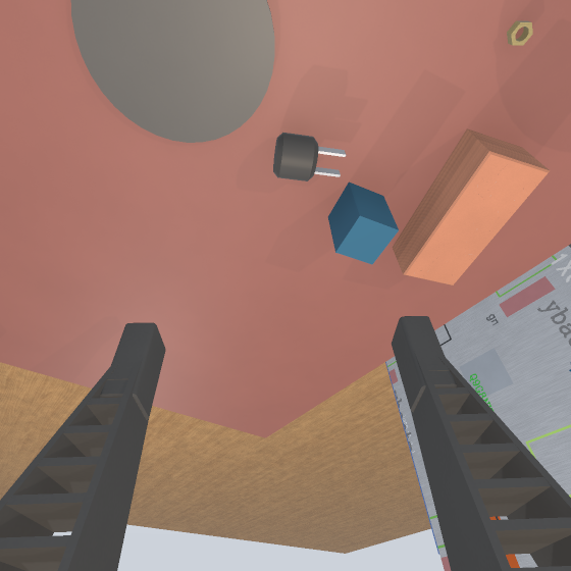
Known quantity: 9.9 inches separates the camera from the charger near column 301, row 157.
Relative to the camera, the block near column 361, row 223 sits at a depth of 10.5 inches.
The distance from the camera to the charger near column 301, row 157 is 9.9 inches.
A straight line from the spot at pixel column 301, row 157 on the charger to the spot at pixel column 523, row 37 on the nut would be 6.1 inches long.
